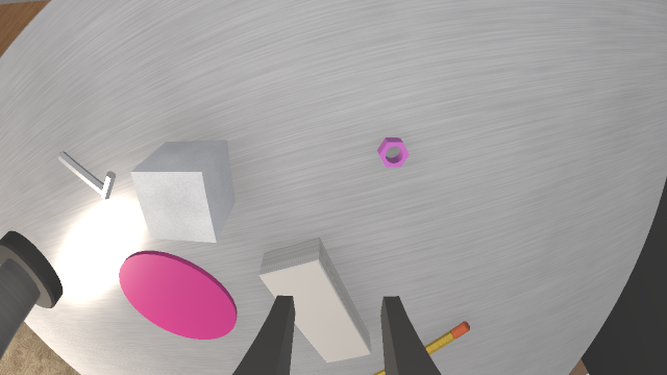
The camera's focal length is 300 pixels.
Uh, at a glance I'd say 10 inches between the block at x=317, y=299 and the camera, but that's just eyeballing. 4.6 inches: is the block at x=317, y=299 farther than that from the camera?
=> yes
